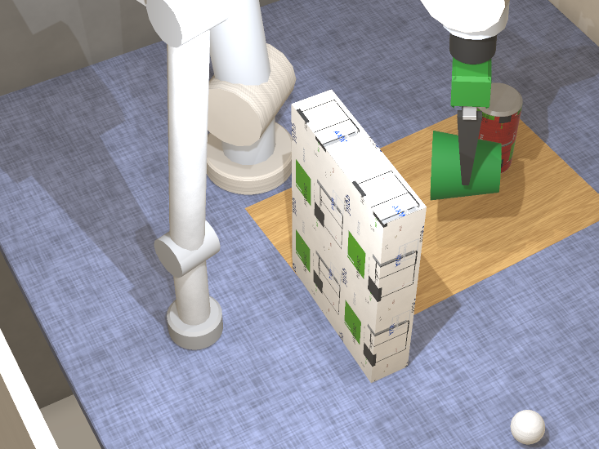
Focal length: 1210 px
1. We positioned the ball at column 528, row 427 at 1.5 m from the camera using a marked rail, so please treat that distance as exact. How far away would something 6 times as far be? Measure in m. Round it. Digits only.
9
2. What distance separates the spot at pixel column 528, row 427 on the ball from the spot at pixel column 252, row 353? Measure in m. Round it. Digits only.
0.4
